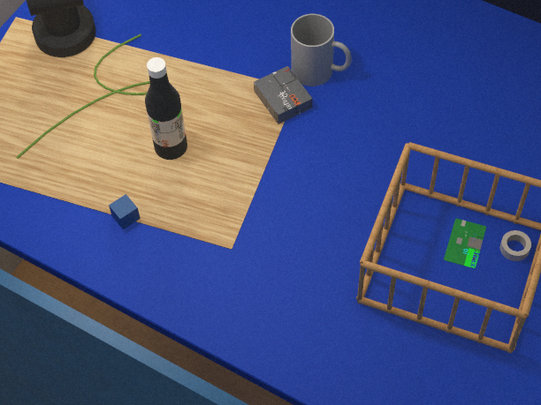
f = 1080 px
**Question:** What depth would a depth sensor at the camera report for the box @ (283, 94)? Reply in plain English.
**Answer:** The box @ (283, 94) is at a depth of 1.96 m.

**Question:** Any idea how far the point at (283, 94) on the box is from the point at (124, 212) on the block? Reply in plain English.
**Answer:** As the crow flies, the point at (283, 94) on the box to the point at (124, 212) on the block is 0.37 m.

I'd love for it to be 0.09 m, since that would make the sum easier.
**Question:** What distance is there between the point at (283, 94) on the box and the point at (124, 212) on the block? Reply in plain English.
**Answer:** The direct distance between the point at (283, 94) on the box and the point at (124, 212) on the block works out to 0.37 m.

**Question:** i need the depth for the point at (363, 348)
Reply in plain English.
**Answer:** Seen from the camera, the point at (363, 348) lies at a depth of 1.73 m.

